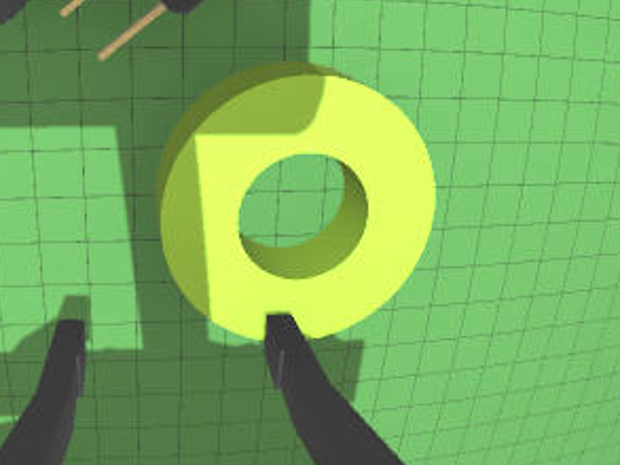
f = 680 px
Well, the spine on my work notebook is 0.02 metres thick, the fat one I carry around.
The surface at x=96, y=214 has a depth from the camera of 0.17 metres.
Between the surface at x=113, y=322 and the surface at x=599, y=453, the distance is 0.21 metres.
